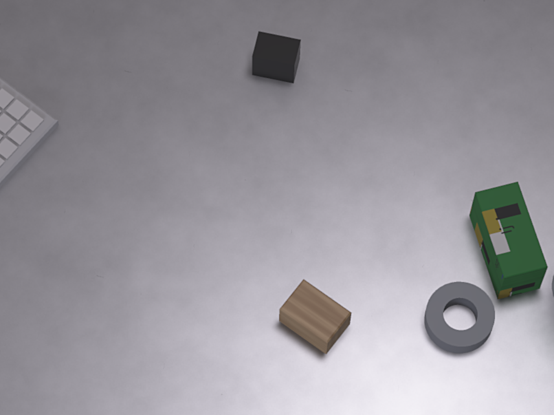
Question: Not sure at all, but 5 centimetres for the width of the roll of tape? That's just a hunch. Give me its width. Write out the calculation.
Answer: Depth ≈ 188.3 cm
Edge pixels: (427, 306), (492, 328)
Apparent size = √((492 - 427)² + (328 - 306)²) = 69 px
Focal length ≈ 2030 px
True size = depth × apparent size / focal length = 188.3 × 69 / 2030 = 6.4 cm
